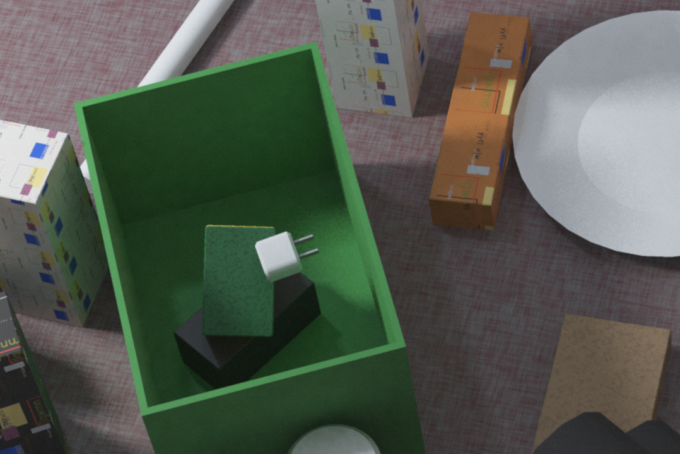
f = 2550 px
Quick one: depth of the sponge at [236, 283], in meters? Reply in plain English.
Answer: 2.01 m, roughly.
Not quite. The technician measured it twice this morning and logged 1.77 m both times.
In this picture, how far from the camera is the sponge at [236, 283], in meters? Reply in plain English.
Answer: The depth is 1.77 m.
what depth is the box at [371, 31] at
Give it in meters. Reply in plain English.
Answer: Depth: 1.87 m.
